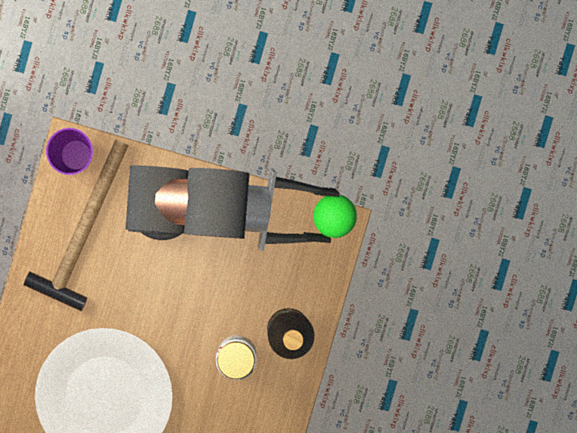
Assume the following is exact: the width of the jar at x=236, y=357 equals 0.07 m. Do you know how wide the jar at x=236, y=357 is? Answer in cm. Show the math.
Physical size ≈ 7.0 cm, as given
There's nothing to calculate: the width is 7.0 cm.
